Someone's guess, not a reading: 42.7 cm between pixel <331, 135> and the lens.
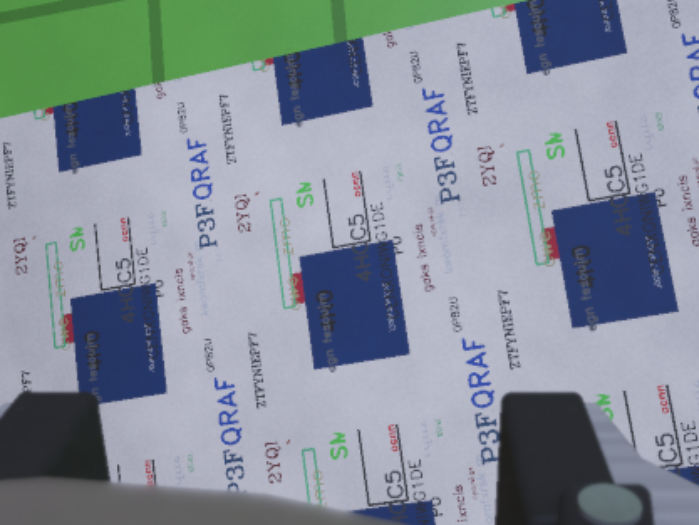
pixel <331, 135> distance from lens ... 25 cm
